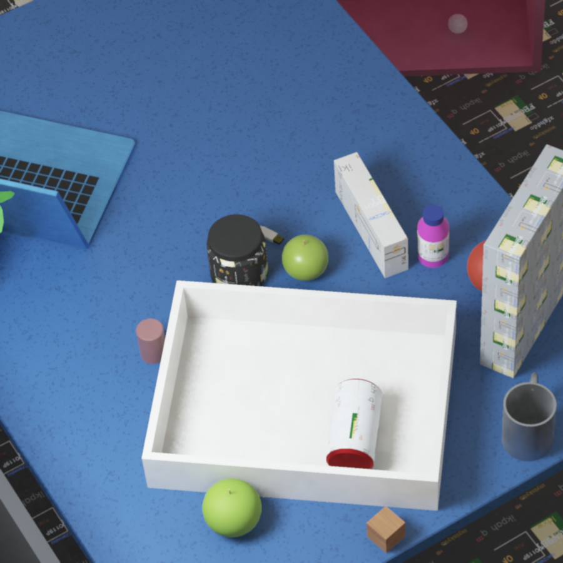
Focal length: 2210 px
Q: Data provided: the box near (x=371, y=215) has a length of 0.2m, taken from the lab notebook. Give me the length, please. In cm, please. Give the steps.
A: Actual size = 20.0 cm (as stated)
There's nothing to calculate: the length is 20.0 cm.
